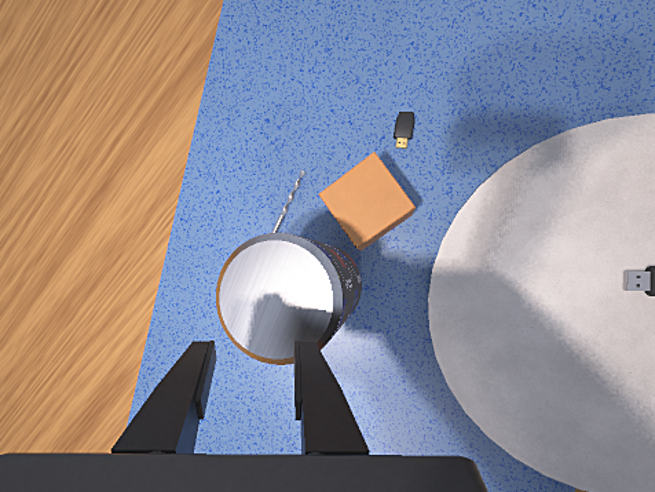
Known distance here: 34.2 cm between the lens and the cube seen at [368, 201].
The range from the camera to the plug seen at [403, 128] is 39.2 cm.
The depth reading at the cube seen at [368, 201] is 34.2 cm.
